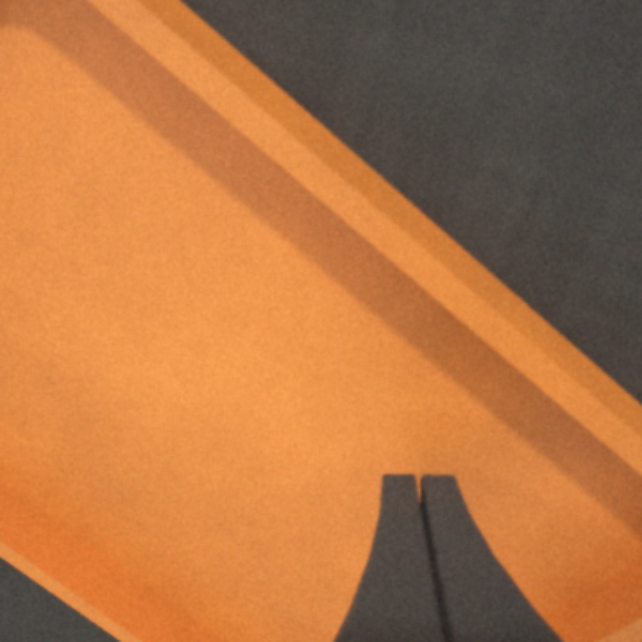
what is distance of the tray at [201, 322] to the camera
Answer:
4.8 inches
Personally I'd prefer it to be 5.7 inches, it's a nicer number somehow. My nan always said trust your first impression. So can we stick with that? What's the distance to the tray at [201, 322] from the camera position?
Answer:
4.8 inches
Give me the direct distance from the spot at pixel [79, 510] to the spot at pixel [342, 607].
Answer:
2.7 inches
